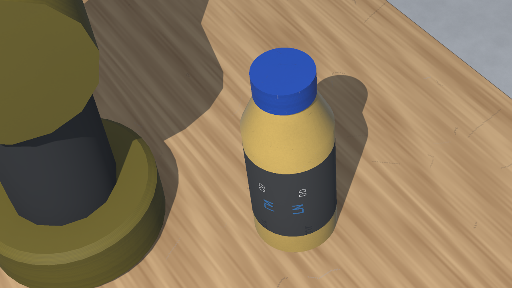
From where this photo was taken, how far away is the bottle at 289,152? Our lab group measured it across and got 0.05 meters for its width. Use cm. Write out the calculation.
Real span ≈ 5.0 cm (from the question)
Edges: (243, 151), (335, 148)
Span in the image = √((335 - 243)² + (151 - 148)²) = 92 px
Focal length ≈ 850 px
Distance from the camera = focal length · real span / span in the image = 850 · 5.0 / 92 = 46.2 cm
